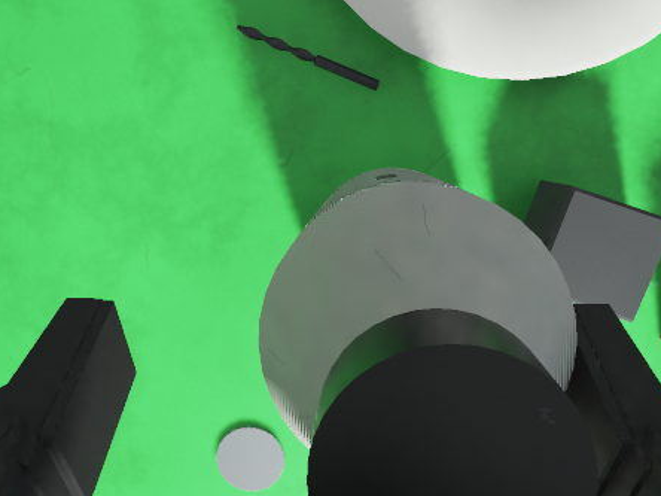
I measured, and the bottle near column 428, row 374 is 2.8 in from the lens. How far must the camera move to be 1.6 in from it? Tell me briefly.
That would be 1.2 in.
